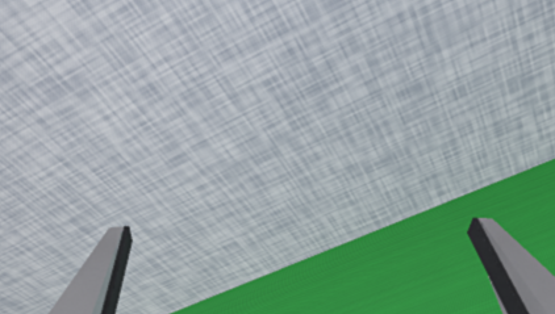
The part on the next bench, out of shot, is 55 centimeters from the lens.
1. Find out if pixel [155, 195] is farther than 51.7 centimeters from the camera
nope
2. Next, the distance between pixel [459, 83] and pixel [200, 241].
29.3 centimeters
